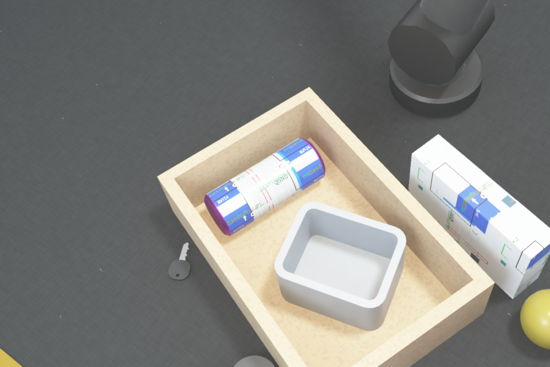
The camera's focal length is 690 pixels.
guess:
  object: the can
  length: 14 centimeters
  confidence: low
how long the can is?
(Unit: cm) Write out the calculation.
Distance from the camera ≈ 76.1 cm
Edges: (212, 218), (318, 152)
Span in the image = √((318 - 212)² + (218 - 152)²) = 125 px
Real span = distance from the camera × span in the image / focal length = 76.1 × 125 / 690 = 13.8 cm
